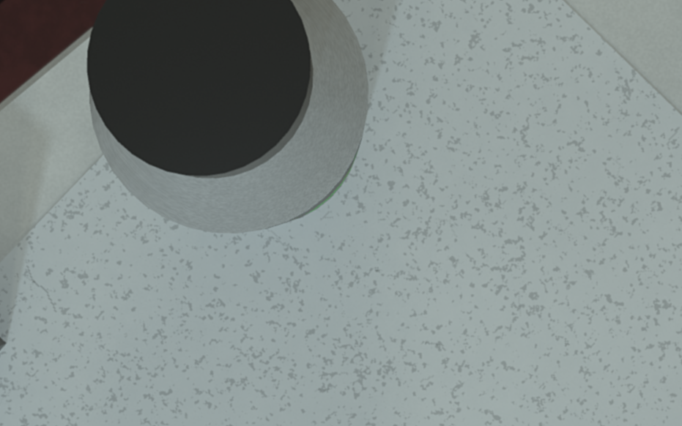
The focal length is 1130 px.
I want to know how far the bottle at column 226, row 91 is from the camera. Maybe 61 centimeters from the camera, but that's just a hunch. approximately 15.1 centimeters
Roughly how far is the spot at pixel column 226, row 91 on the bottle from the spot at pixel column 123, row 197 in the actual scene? approximately 14 centimeters
